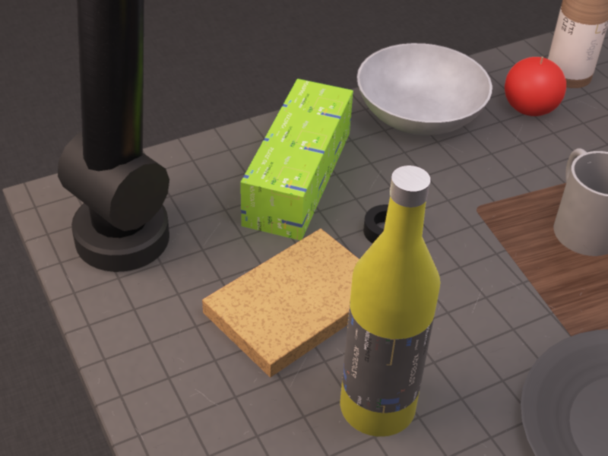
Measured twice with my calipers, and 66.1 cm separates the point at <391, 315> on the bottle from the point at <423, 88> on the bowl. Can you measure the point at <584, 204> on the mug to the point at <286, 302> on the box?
roughly 39 cm
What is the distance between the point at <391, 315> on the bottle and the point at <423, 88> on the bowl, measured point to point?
66.1 cm
